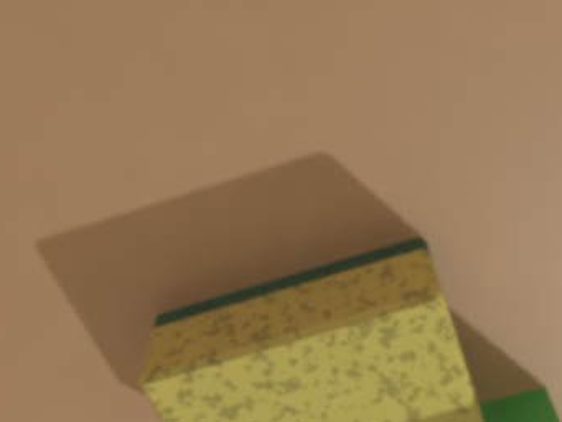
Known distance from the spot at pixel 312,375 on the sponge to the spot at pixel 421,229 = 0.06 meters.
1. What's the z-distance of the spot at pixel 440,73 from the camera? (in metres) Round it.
0.22 meters
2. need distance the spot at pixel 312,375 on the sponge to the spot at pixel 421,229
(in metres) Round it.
0.06 meters
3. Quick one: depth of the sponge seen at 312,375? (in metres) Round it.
0.23 meters
